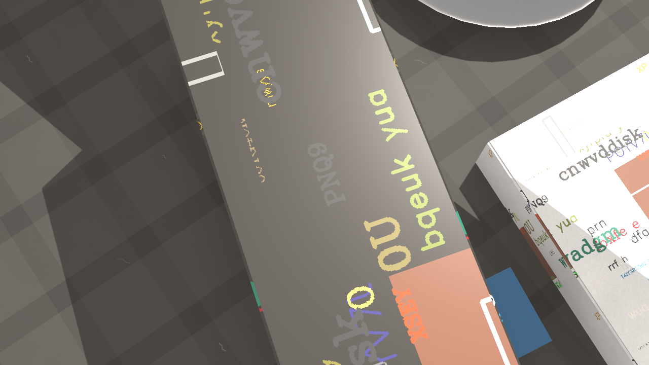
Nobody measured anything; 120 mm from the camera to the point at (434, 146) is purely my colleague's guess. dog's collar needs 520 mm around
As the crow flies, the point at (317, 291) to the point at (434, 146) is 191 mm.
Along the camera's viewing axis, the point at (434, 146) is 398 mm out.
